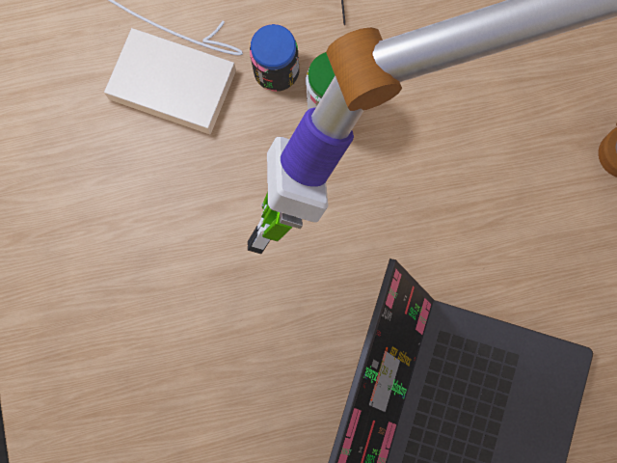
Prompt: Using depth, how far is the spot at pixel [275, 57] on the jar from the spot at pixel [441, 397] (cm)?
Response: 50.8

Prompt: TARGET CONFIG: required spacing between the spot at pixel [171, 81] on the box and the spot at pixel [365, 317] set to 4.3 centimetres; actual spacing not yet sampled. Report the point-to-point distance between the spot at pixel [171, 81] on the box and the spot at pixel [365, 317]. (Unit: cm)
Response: 43.2

